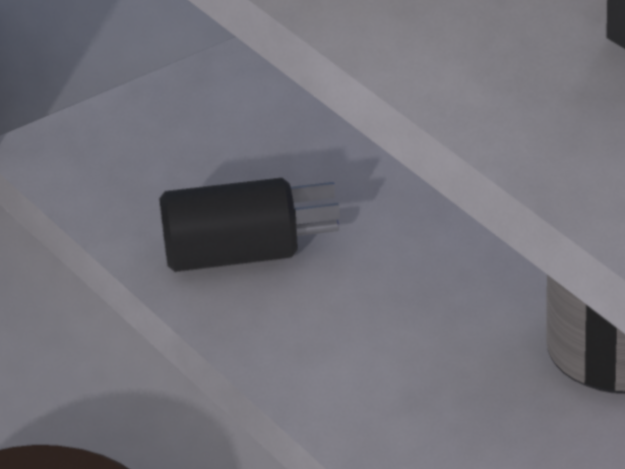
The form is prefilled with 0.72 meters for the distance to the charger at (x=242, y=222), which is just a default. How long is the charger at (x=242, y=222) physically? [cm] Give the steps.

Depth ≈ 90.1 cm
Edge pixels: (162, 232), (338, 211)
Size in pixels = √((338 - 162)² + (232 - 211)²) = 177 px
Focal length ≈ 2540 px
True size = depth · size in pixels / focal length = 90.1 · 177 / 2540 = 6.3 cm
